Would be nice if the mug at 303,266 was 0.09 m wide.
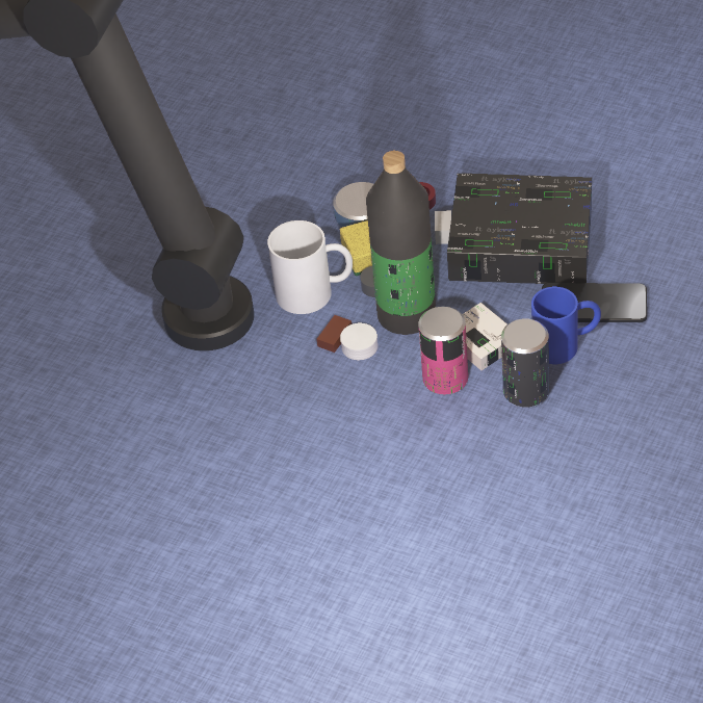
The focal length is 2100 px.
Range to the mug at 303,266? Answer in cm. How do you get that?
Real size ≈ 12.1 cm
Edges: (267, 241), (331, 291)
Size in pixels = √((331 − 267)² + (291 − 241)²) = 81 px
Depth = focal length × real size / size in pixels = 2100 × 12.1 / 81 = 313.7 cm
